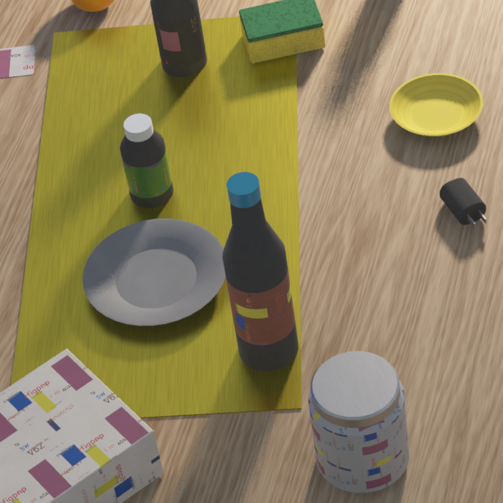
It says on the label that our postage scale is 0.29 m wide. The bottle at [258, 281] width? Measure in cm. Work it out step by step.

Distance ≈ 178.8 cm
Edges: (226, 276), (287, 266)
Apparent size = sqrt((287 - 226)^2 + (276 - 266)^2) = 62 px
Focal length ≈ 1900 px
Physical size = distance * apparent size / focal length = 178.8 * 62 / 1900 = 5.8 cm
